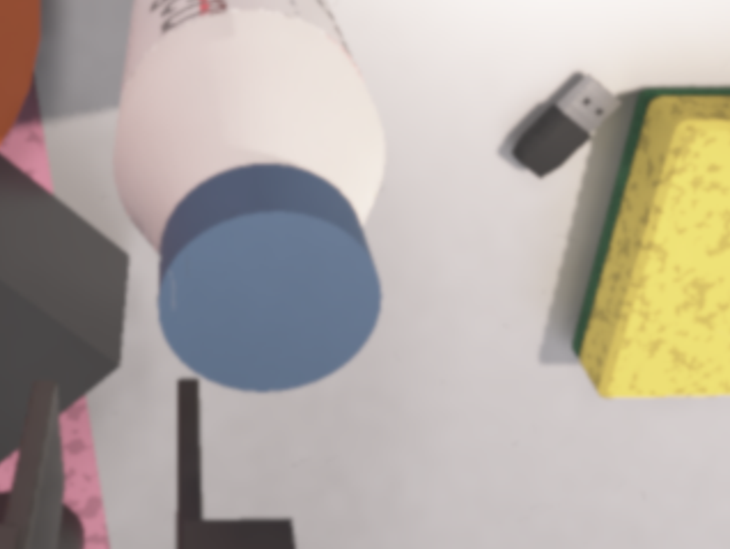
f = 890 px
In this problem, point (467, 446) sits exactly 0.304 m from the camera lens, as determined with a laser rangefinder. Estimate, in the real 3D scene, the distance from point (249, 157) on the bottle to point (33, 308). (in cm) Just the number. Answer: 9.8
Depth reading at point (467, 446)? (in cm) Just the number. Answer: 30.4
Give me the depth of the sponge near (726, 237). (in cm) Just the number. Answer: 24.1
